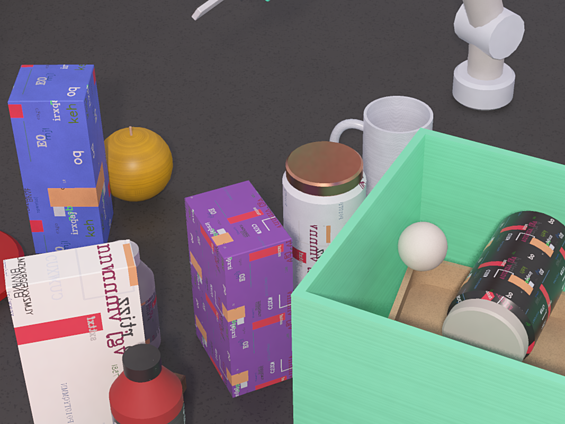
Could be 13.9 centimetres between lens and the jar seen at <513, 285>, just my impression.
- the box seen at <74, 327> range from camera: 96 centimetres.
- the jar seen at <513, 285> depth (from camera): 94.9 centimetres.
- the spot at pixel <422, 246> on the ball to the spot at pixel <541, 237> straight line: 9.9 centimetres.
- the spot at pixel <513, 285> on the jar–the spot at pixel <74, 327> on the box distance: 35.1 centimetres.
